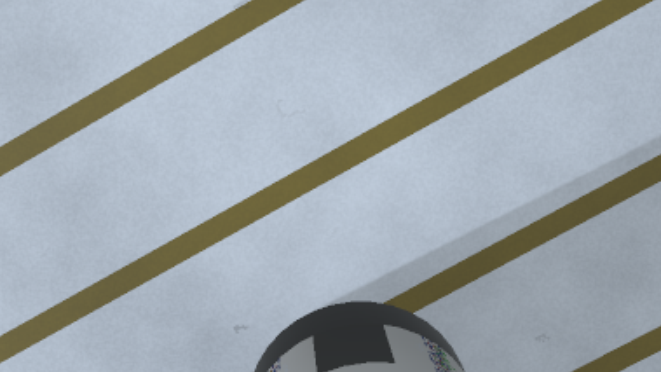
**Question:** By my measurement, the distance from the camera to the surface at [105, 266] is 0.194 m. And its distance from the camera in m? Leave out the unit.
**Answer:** 0.194

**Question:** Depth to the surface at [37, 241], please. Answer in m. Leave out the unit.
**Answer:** 0.192

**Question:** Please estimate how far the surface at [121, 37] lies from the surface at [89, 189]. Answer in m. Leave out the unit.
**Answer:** 0.029

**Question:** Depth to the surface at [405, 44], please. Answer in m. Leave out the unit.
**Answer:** 0.188

